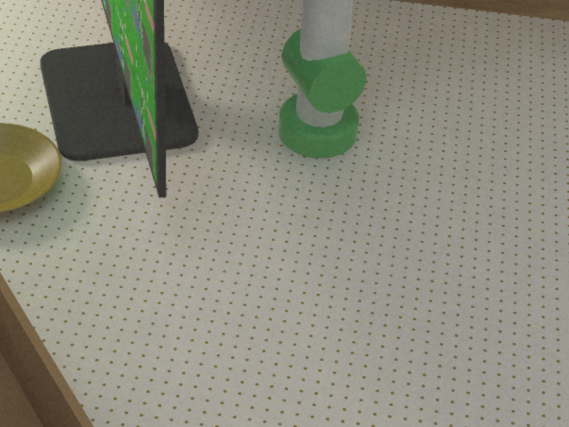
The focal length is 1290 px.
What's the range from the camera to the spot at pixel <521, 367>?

About 1.32 m

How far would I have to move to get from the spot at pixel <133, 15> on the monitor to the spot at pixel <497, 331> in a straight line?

About 0.5 m

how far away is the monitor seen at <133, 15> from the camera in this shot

About 1.32 m

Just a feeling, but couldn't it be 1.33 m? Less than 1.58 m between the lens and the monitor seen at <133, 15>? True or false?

True

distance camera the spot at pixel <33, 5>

About 1.75 m

